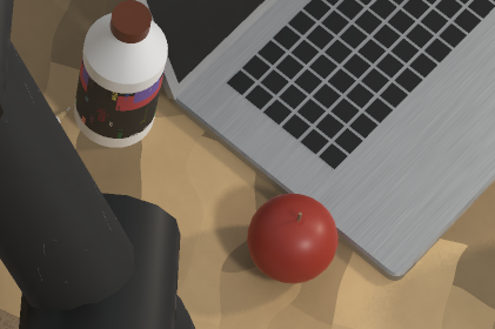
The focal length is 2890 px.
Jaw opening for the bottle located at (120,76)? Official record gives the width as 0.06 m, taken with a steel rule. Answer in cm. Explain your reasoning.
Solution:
Real size = 6.0 cm (as stated)
There's nothing to calculate: the width is 6.0 cm.
